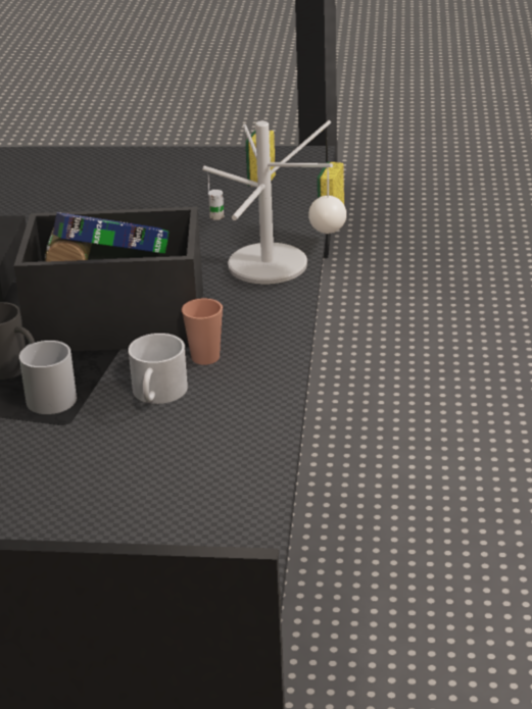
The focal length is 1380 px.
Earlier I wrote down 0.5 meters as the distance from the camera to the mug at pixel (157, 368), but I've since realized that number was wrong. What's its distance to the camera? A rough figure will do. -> 2.2 meters
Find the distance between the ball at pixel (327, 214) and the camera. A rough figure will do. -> 2.4 meters
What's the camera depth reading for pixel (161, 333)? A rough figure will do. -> 2.4 meters
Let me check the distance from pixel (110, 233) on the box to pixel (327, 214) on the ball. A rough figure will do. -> 0.4 meters
